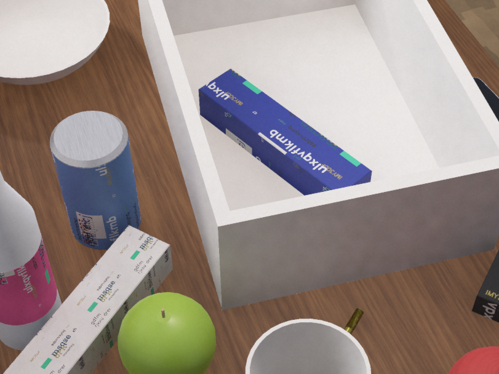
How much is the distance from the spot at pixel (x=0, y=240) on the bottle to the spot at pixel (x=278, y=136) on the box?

12.4 inches.

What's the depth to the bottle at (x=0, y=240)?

27.1 inches.

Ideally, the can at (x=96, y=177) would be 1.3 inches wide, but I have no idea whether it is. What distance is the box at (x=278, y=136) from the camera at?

35.5 inches.

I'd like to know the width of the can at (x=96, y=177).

2.5 inches.

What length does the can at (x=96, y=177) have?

5 inches.

